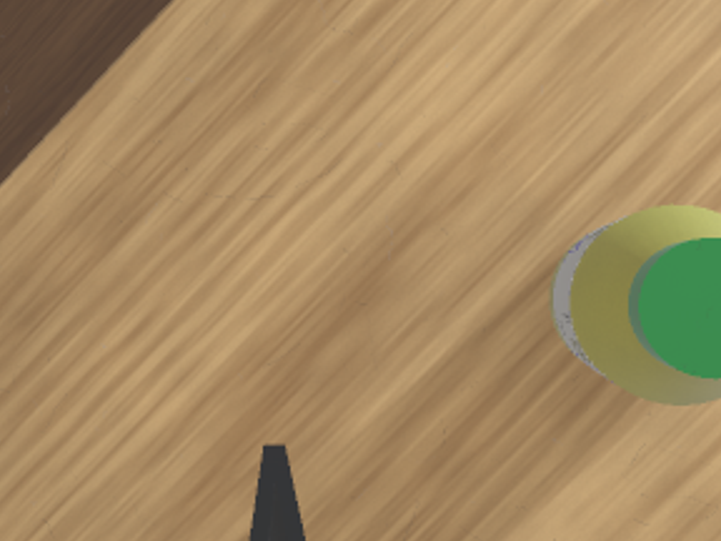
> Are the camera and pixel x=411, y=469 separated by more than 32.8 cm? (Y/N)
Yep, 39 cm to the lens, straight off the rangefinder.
Y
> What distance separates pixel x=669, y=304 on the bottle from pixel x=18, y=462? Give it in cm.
I get 30.9 cm.
